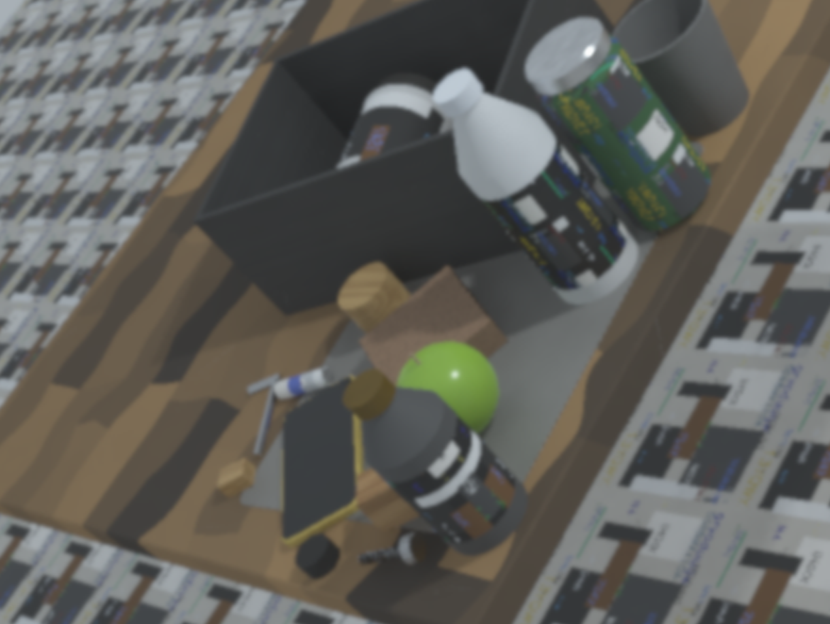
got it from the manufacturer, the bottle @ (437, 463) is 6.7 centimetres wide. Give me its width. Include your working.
True size = 6.7 cm (as stated)
There's nothing to calculate: the width is 6.7 cm.
